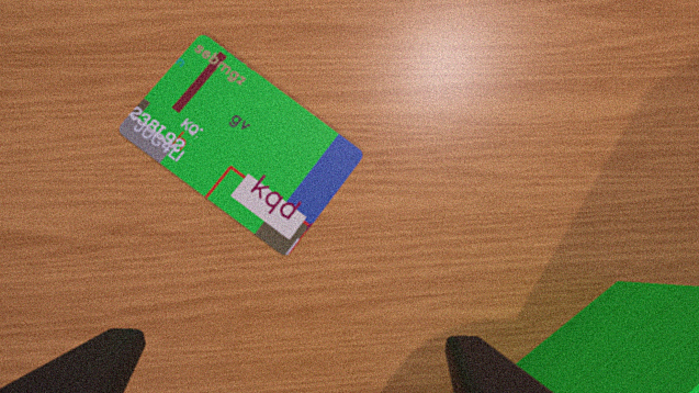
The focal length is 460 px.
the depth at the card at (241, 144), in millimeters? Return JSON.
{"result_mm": 191}
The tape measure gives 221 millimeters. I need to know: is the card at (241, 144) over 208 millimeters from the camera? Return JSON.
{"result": true}
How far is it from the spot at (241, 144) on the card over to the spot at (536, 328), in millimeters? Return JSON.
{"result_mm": 166}
